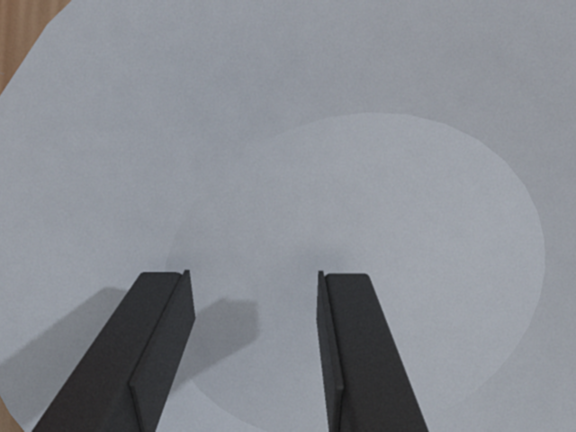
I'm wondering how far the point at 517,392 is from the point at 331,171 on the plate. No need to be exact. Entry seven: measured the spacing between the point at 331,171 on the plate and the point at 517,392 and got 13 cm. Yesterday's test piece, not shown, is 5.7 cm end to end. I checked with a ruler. It's 13 cm, as stated.
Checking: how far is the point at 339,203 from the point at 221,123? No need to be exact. Straight line: 5 cm.
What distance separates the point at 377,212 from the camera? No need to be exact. It's 13 cm away.
